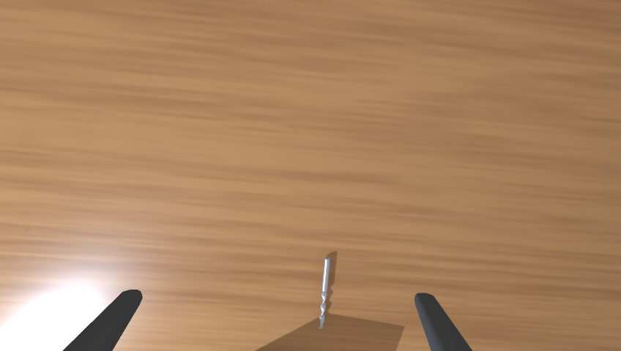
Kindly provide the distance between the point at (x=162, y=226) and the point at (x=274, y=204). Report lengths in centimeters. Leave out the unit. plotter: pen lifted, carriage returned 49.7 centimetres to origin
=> 6.8
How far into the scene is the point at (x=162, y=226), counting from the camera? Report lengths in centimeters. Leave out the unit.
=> 20.2
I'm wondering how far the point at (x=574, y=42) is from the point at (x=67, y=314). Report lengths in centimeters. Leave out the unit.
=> 33.8
